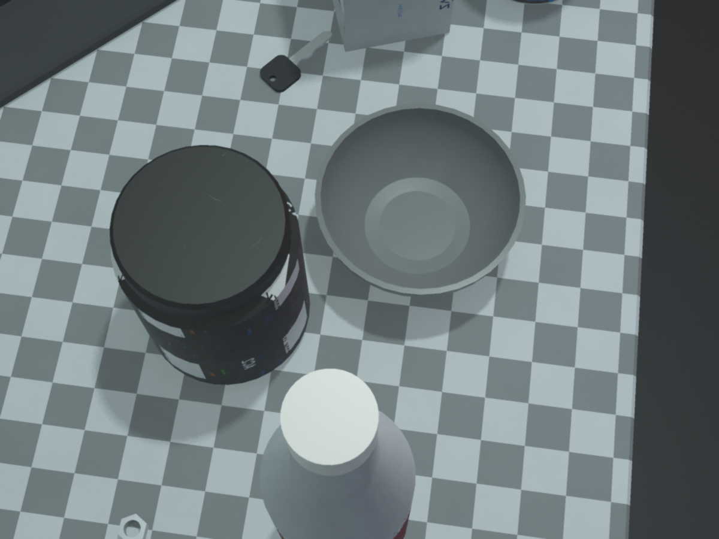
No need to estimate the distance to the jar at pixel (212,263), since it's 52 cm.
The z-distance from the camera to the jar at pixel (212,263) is 52 cm.
